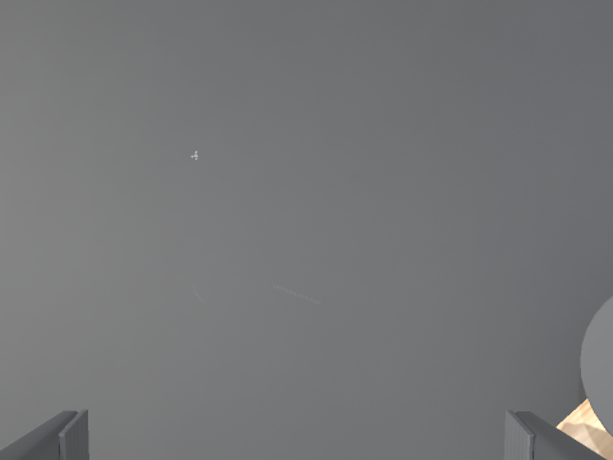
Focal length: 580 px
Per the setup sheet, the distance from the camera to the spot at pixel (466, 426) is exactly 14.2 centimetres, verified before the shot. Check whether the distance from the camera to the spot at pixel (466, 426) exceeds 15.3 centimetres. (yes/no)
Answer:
no
